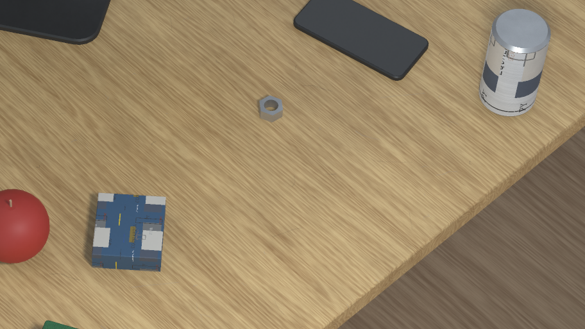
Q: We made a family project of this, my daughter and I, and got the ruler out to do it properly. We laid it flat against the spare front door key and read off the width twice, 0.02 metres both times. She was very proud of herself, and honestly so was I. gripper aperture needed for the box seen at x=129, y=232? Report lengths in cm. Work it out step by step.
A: Distance from the camera ≈ 228.6 cm
Edge pixels: (94, 230), (163, 234)
Size in pixels = sqrt((163 - 94)^2 + (234 - 230)^2) = 69 px
Focal length ≈ 2100 px
Real size = distance from the camera * size in pixels / focal length = 228.6 * 69 / 2100 = 7.5 cm
